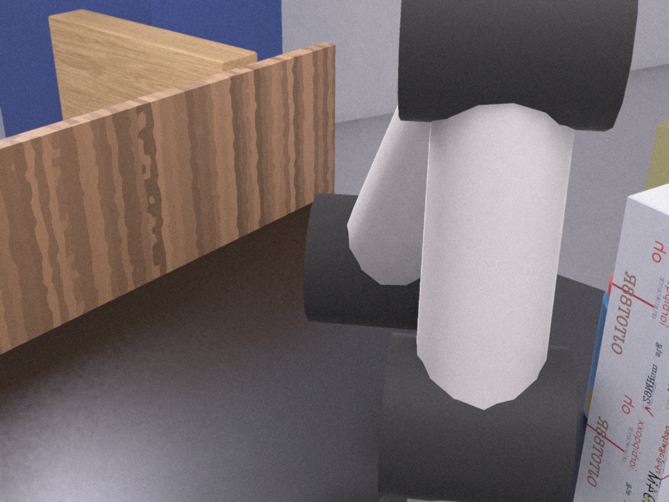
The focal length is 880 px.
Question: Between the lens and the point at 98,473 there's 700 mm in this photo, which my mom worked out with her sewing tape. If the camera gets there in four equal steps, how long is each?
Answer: That comes to 175 mm.

